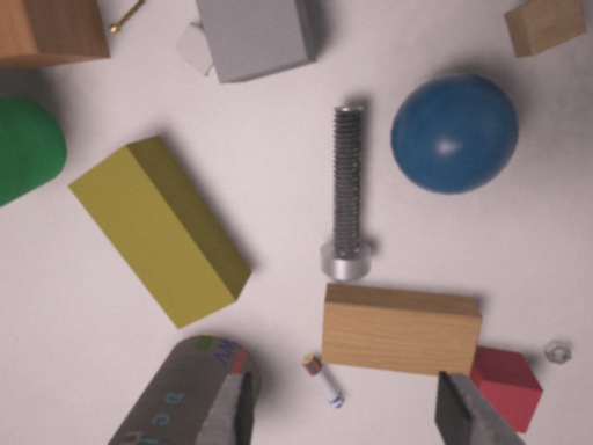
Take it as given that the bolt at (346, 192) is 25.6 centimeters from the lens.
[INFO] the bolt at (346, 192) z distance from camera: 25.6 centimeters
